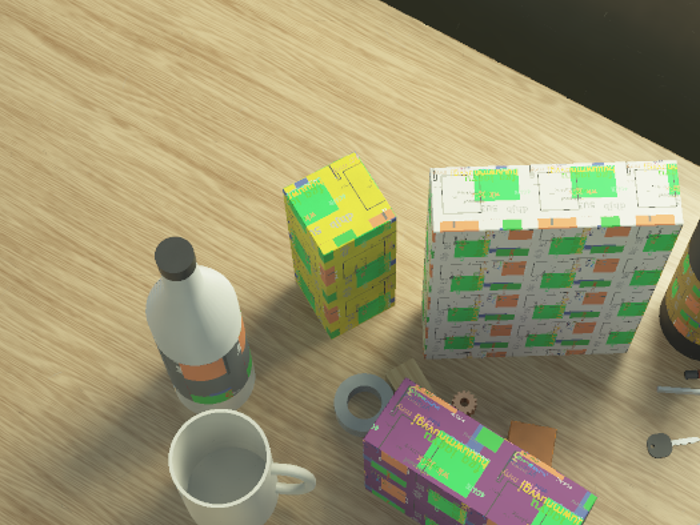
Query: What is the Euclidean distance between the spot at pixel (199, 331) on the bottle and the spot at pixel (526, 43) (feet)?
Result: 2
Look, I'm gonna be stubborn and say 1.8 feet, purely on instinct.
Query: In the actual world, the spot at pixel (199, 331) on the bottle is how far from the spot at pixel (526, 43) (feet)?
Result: 2
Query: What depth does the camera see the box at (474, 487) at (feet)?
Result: 4.1
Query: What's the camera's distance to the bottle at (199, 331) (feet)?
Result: 4.2
